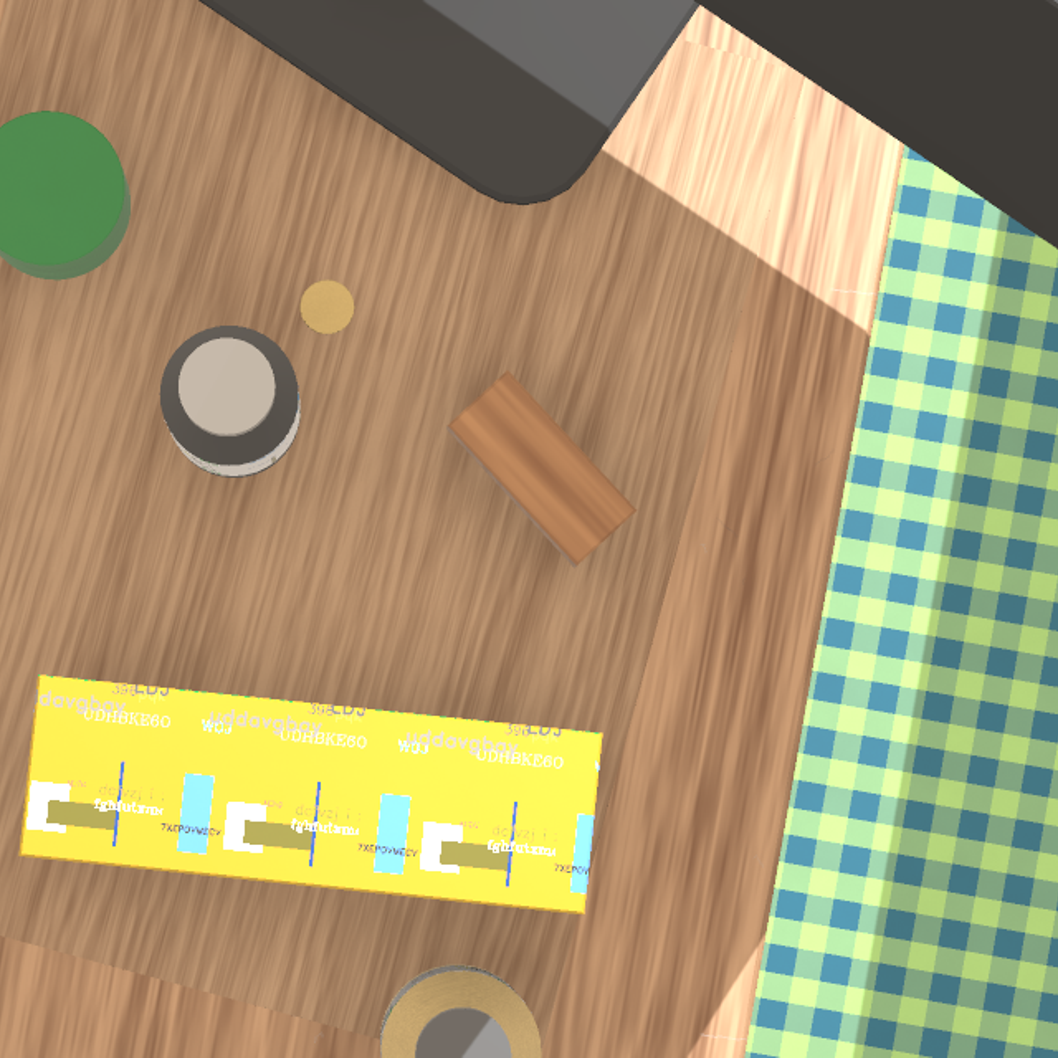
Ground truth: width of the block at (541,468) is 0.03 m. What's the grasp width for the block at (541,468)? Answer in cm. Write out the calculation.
True size = 3.0 cm (given)
Answer: 3.0 cm
